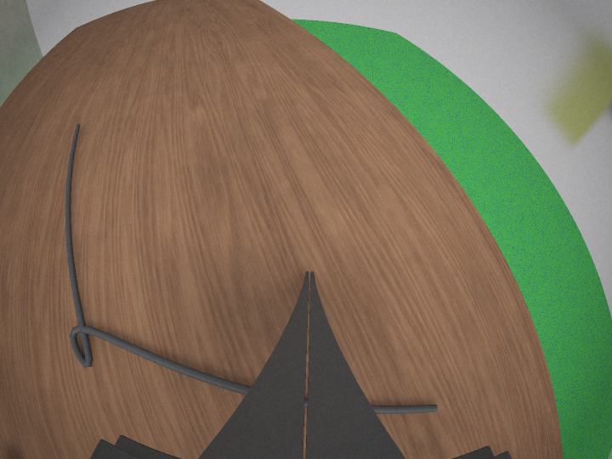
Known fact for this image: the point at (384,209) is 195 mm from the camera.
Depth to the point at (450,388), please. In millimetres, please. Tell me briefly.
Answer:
The depth is 131 mm.
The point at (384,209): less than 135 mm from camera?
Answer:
no
